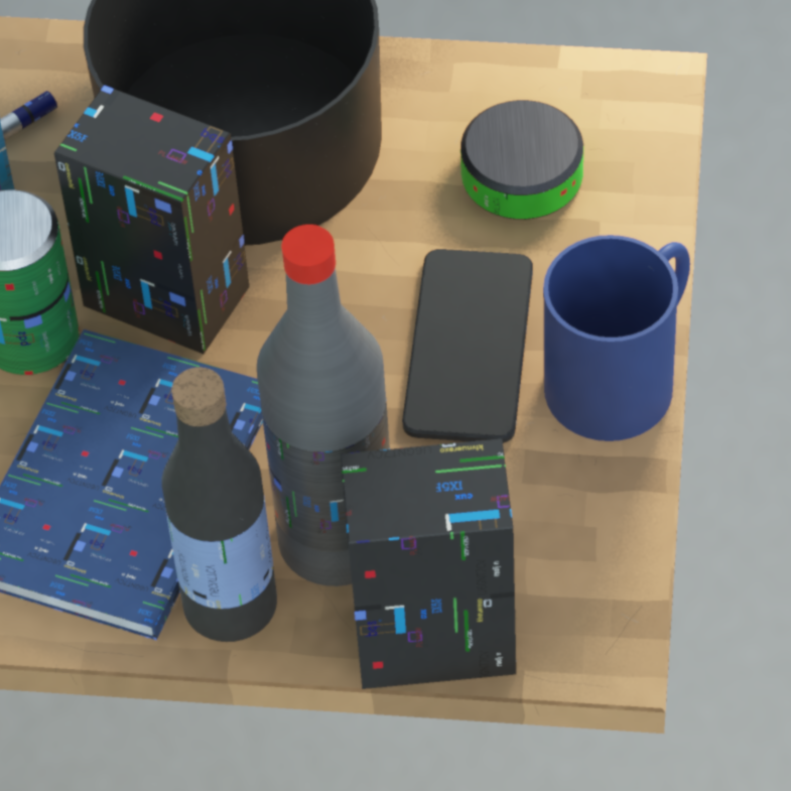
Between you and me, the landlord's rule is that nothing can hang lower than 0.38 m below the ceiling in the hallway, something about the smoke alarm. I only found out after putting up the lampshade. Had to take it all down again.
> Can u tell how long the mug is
roughly 0.13 m
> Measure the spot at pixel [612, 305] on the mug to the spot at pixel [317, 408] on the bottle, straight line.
roughly 0.3 m
